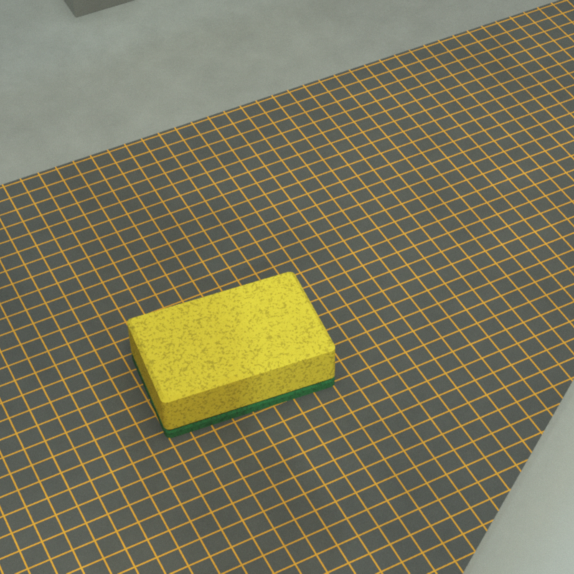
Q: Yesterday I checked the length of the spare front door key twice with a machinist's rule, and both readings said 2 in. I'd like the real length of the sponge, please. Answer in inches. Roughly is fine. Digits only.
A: 4
